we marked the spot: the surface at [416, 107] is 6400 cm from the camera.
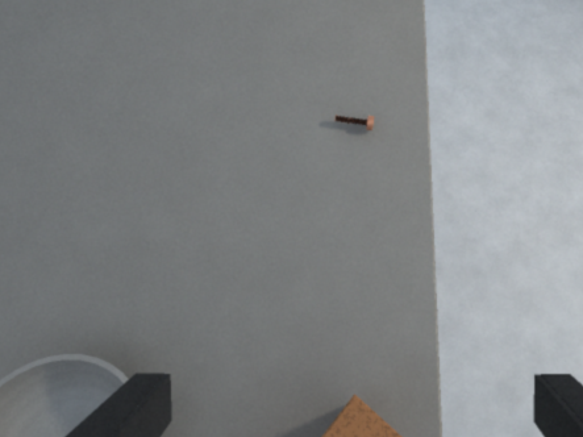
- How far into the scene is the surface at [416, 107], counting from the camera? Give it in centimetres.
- About 37.4 cm, going by the photo. Is 6400 cm a typo?
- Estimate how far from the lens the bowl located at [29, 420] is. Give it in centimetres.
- 28.4 cm
